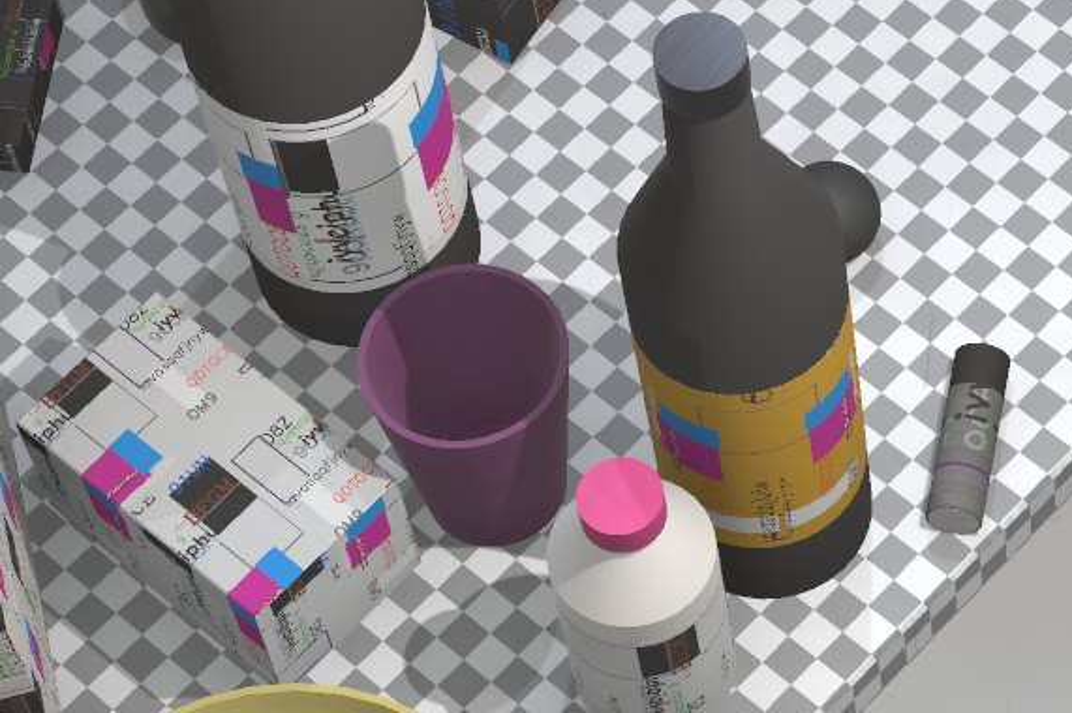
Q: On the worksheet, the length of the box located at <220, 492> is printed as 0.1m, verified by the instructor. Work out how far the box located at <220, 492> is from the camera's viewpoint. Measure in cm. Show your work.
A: Actual span ≈ 10.0 cm (from the question)
Edges: (74, 369), (368, 611)
Apparent span = sqrt((368 - 74)^2 + (611 - 369)^2) = 381 px
Focal length ≈ 4610 px
Depth = focal length * actual span / apparent span = 4610 * 10.0 / 381 = 121.0 cm
